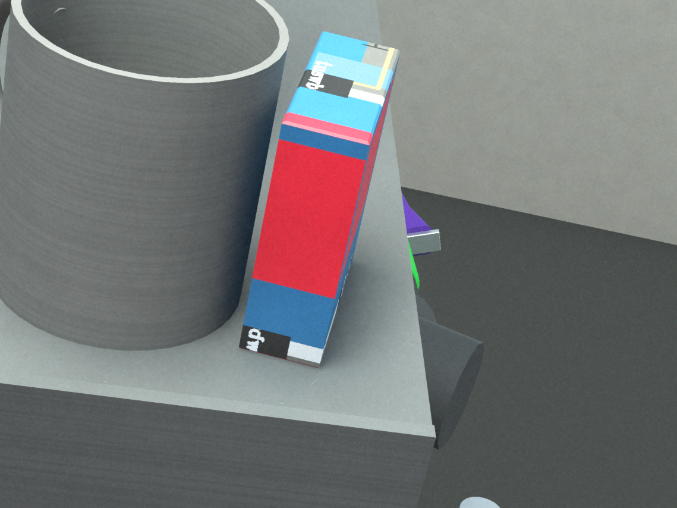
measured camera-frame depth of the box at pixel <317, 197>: 51.7 centimeters
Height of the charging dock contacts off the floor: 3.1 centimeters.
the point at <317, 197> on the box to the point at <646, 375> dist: 303.6 centimeters
